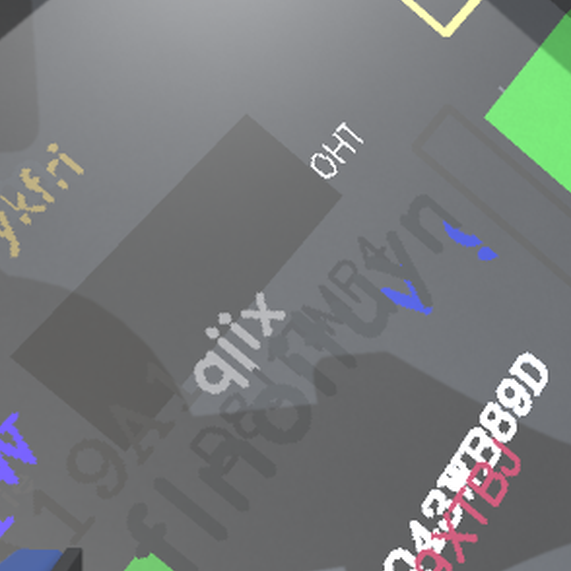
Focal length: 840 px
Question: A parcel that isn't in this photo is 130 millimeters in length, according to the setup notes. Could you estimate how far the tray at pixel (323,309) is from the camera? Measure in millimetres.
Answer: 128 millimeters.

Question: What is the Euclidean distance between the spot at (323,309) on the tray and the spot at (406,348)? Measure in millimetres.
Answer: 14 millimeters.

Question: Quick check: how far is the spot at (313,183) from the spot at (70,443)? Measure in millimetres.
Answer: 53 millimeters.

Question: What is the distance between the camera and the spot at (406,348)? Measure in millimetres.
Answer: 129 millimeters.

